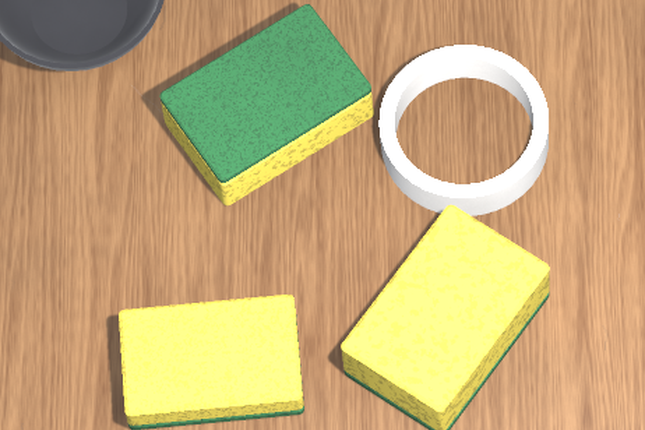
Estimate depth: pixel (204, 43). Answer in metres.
2.32 m.

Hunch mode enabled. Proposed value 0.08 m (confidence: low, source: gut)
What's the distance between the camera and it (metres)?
2.32 m.

